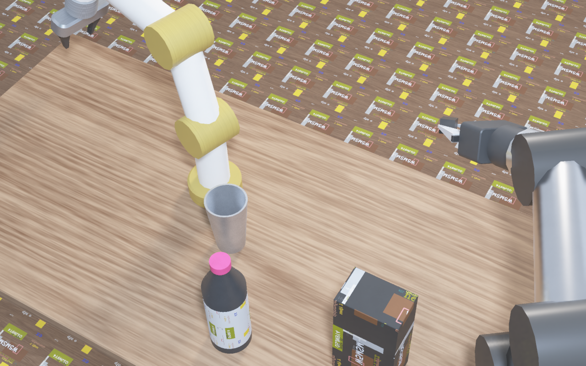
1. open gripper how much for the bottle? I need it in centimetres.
6.3 cm
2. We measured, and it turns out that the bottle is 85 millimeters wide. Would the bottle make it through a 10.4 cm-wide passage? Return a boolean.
true
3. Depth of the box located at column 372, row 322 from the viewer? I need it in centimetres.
154.4 cm
